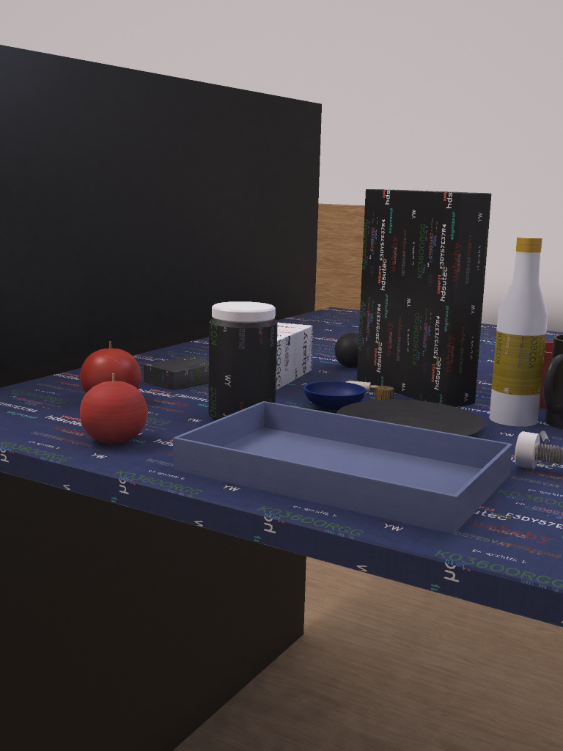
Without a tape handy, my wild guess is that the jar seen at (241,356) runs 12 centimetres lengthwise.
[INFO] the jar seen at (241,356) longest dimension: 13.2 centimetres.
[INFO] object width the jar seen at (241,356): 8.1 centimetres.
